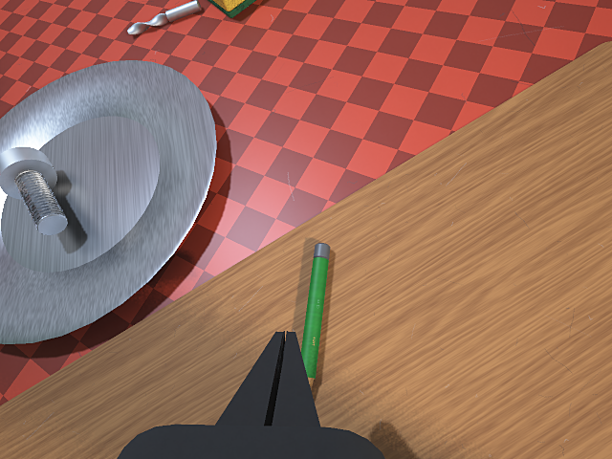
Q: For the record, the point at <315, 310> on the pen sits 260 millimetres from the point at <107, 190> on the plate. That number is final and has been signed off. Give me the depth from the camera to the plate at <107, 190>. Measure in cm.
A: 40.4
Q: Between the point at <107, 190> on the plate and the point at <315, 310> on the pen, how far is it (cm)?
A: 26
